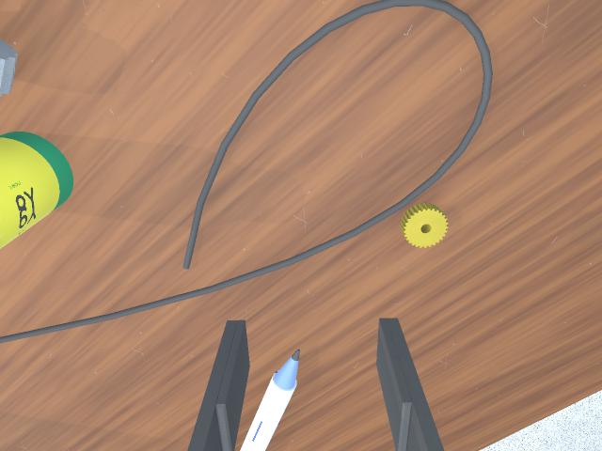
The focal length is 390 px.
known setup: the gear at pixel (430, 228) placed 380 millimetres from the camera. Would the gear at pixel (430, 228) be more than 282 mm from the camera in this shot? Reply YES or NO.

YES

